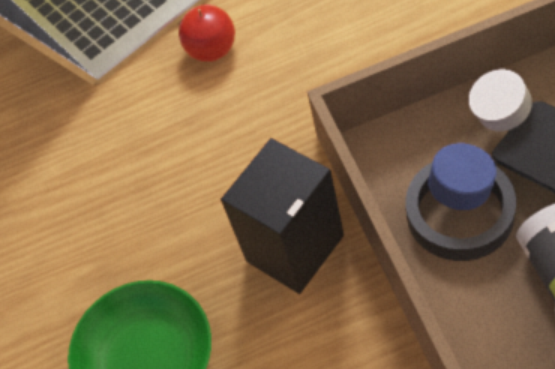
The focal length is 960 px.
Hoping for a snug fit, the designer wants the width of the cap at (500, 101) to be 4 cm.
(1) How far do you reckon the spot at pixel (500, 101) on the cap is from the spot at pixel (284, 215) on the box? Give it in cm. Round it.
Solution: 24
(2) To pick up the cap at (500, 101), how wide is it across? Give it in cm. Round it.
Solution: 5
